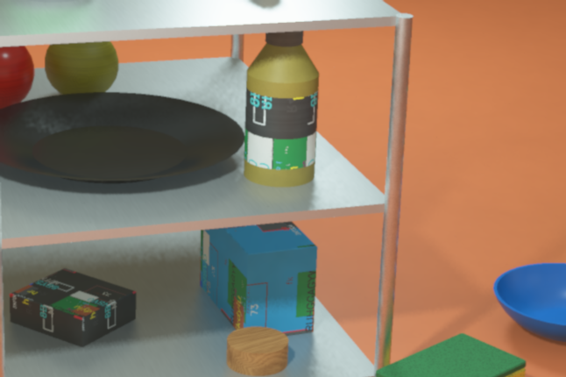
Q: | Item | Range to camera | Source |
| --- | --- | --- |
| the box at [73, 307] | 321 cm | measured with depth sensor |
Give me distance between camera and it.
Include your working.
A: Depth ~ 321.0 cm (from the question)
There's nothing to calculate: the depth is 321.0 cm.
